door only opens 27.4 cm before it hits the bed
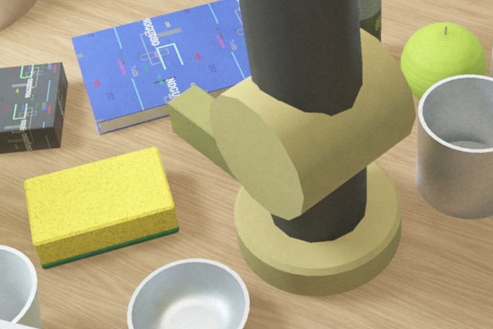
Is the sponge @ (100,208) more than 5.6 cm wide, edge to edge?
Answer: yes
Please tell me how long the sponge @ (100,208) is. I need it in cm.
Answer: 11.4 cm
